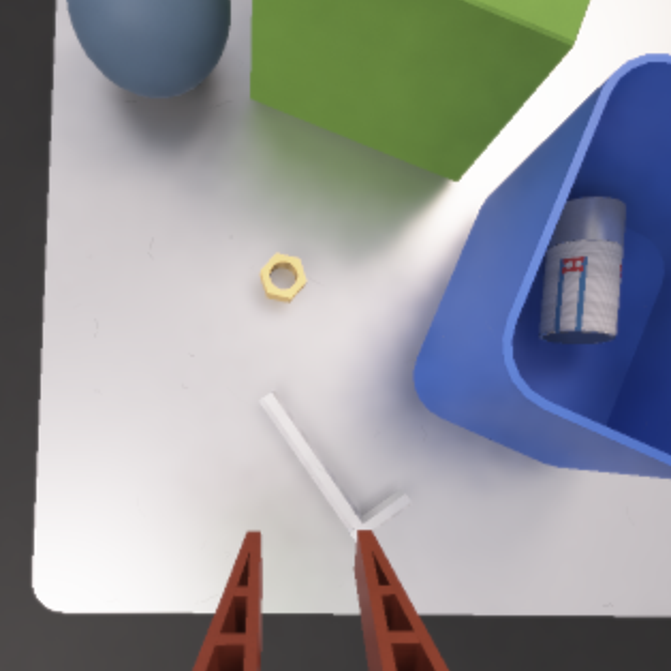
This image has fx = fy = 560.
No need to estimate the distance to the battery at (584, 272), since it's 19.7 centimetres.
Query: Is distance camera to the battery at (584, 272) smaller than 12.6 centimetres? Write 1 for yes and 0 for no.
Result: 0
